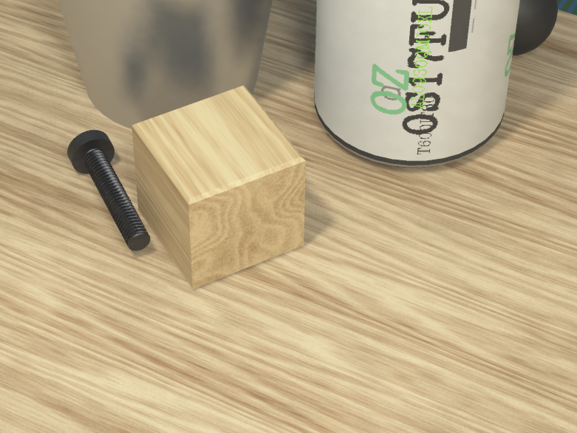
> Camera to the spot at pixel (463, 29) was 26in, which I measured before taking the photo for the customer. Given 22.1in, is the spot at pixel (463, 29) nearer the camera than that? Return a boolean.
False
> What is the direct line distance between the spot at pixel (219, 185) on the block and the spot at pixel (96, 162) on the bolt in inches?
3.3in.
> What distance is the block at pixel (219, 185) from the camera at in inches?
25in.
